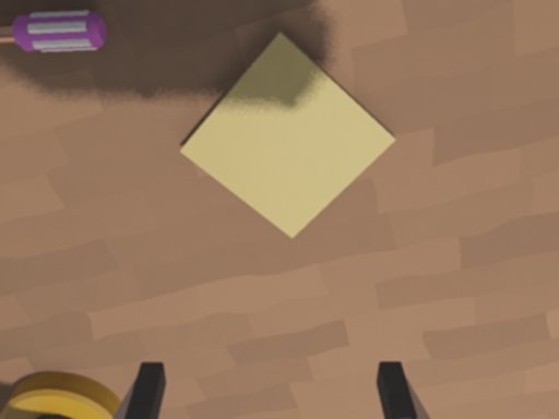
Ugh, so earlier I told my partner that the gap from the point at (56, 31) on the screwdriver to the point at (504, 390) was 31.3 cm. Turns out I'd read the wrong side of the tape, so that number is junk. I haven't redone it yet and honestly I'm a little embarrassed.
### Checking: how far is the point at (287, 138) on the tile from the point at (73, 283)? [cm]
My estimate is 17.7 cm.

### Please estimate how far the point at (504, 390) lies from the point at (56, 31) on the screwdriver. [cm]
Around 37.8 cm, point to point.

